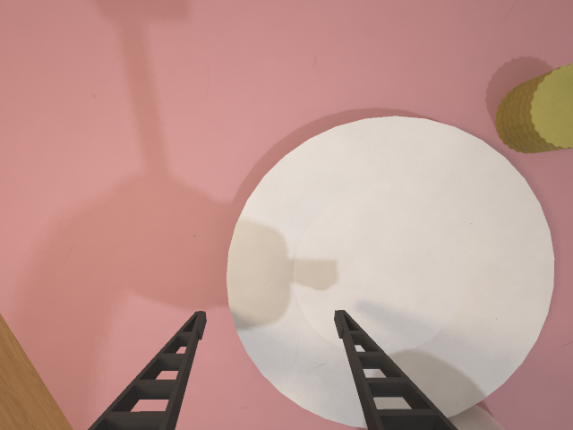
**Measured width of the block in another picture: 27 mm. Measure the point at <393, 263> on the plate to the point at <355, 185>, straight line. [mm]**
58

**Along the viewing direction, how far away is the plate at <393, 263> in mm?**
185

